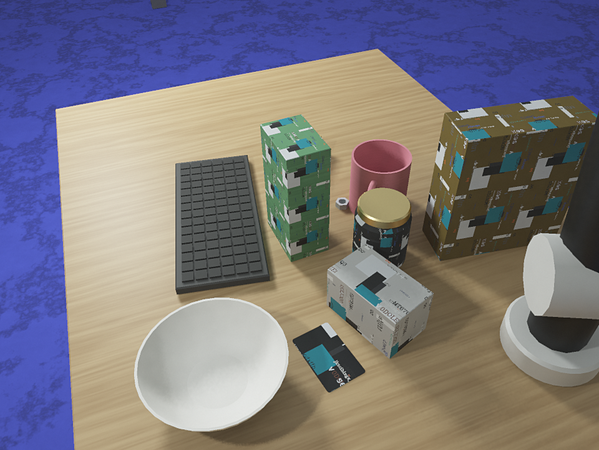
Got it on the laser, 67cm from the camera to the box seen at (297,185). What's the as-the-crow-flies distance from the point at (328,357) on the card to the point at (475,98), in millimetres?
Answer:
2144
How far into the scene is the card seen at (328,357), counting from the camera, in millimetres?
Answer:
638
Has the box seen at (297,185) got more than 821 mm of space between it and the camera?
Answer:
No.
